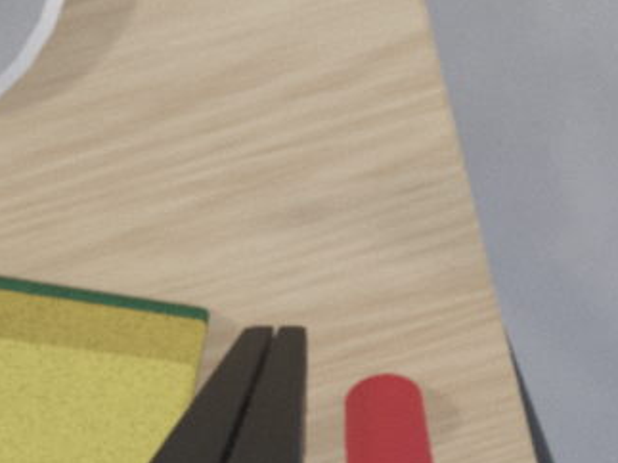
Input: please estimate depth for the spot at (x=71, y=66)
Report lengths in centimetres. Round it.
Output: 19
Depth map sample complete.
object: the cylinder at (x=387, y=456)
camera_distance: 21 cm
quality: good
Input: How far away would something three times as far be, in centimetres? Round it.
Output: 63
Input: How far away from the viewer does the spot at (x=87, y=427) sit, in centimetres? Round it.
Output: 21
